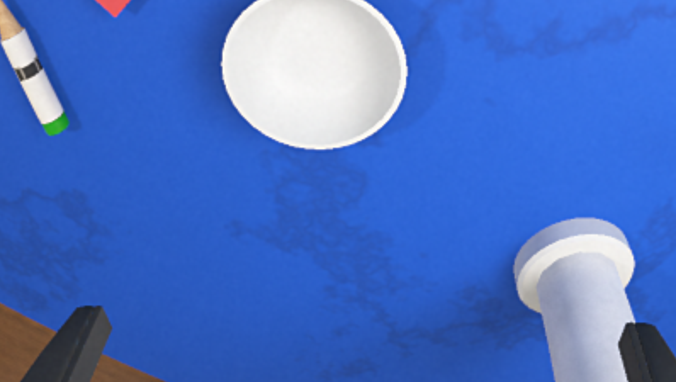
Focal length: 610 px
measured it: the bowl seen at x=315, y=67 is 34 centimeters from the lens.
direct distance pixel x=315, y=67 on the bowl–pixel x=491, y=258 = 19.7 centimeters.
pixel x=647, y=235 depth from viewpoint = 41.2 centimeters.
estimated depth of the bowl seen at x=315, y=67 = 34 centimeters.
